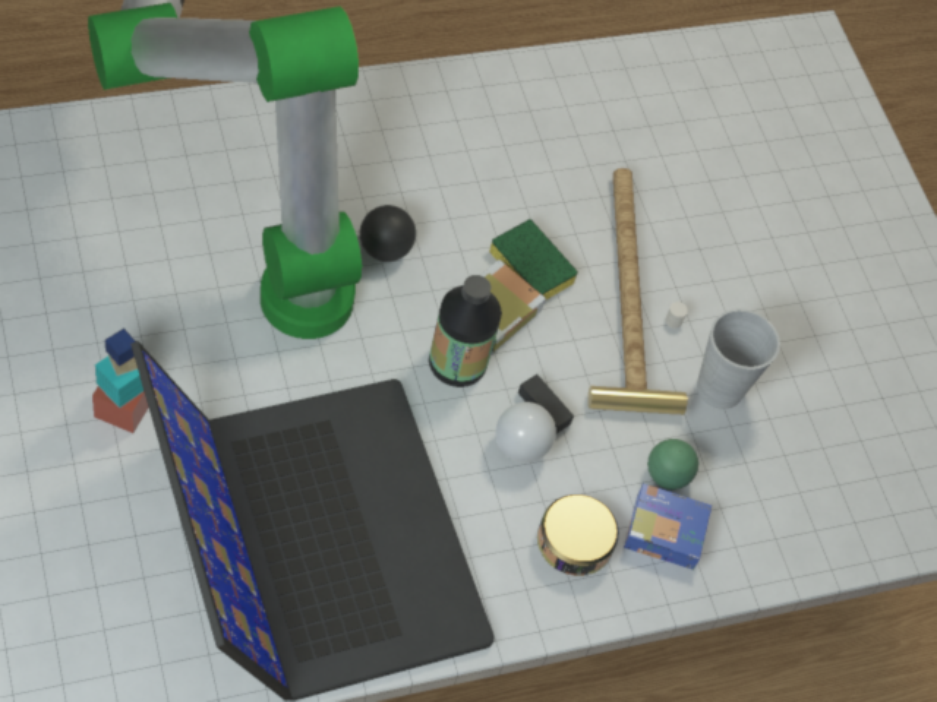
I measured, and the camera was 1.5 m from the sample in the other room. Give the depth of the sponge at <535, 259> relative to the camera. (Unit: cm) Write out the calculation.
Actual span ≈ 9.8 cm
Edges: (507, 231), (559, 291)
Span in the image = √((559 - 507)² + (291 - 231)²) = 79 px
Focal length ≈ 1740 px
Distance = focal length × actual span / span in the image = 1740 × 9.8 / 79 = 215.8 cm
